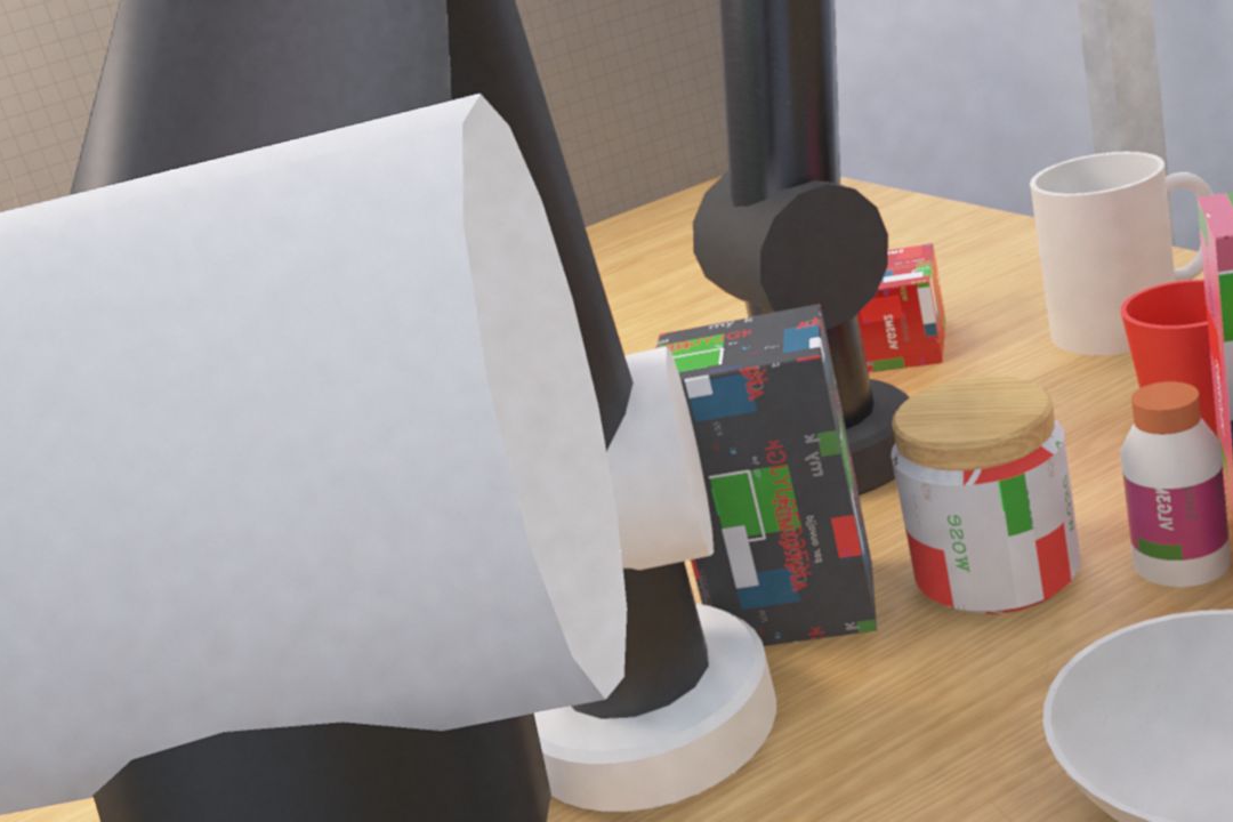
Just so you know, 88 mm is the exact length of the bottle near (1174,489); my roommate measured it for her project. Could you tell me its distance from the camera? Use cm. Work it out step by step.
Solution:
Physical span ≈ 8.8 cm (given)
Edges: (1164, 383), (1183, 585)
Apparent span = √((1183 - 1164)² + (585 - 383)²) = 203 px
Focal length ≈ 1410 px
Depth = focal length × physical span / apparent span = 1410 × 8.8 / 203 = 61.1 cm
